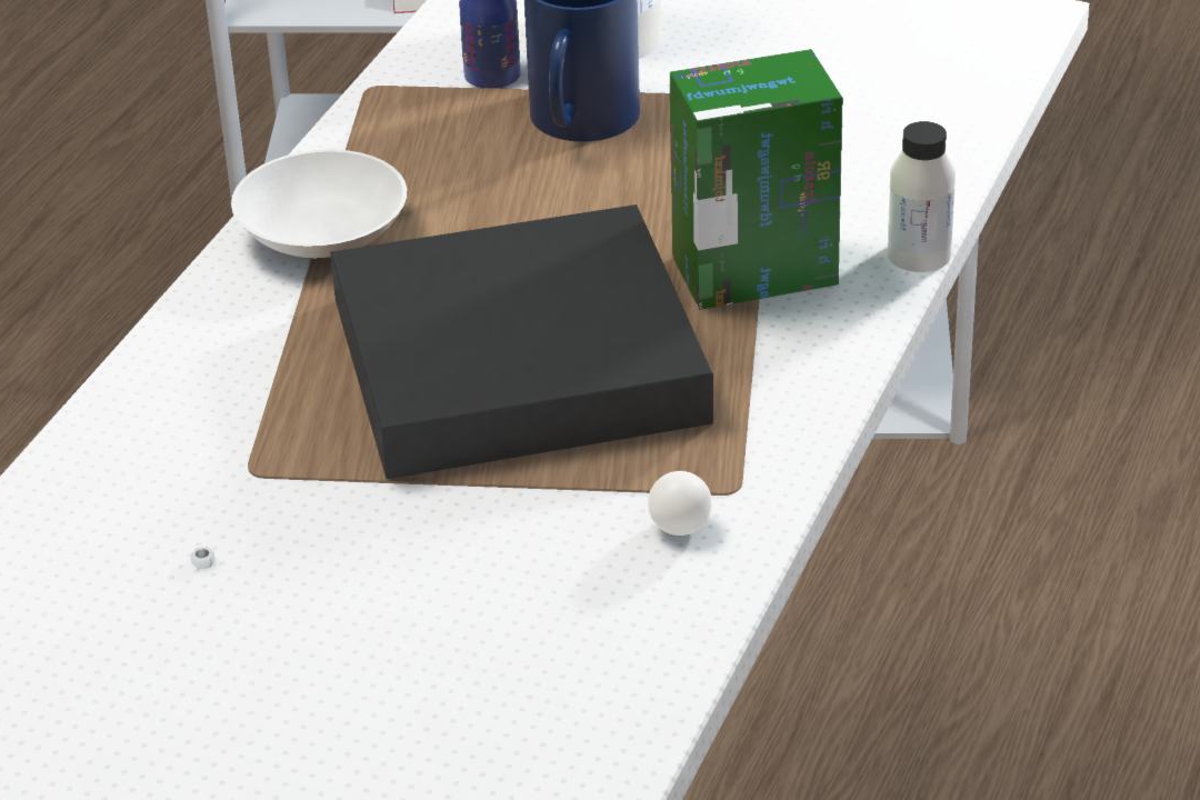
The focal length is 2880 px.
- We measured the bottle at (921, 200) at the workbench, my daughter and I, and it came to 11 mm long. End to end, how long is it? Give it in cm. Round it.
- I think there's been a mix-up: it looks like 11 centimeters, not 11 mm.
